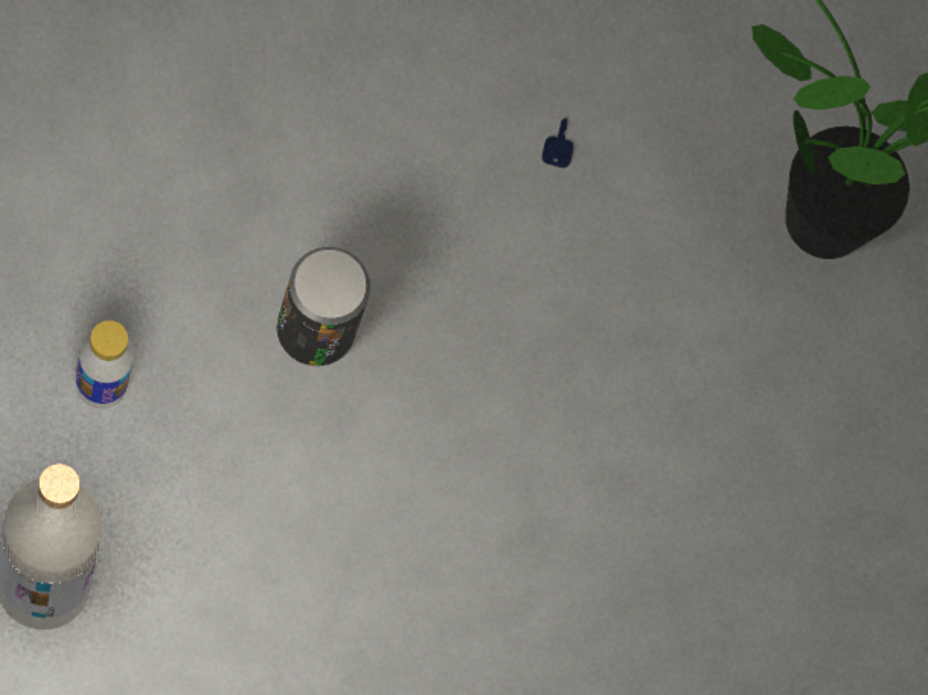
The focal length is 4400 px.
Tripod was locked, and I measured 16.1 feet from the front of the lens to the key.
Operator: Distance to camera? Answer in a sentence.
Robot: The range from the camera to the key is 16.1 feet.
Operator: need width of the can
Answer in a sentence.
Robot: The true width of the can is 0.3 feet.
